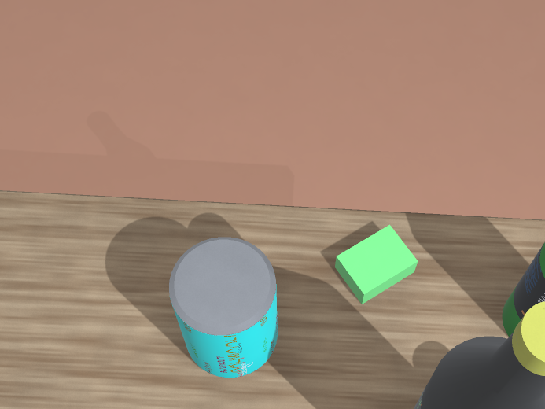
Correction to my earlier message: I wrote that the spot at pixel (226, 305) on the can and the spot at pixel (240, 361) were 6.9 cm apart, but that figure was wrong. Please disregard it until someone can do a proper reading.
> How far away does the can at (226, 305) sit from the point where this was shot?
56.9 cm
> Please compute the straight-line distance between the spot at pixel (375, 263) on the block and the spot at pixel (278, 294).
8.5 cm
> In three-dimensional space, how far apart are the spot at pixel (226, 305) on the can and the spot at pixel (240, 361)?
7 cm
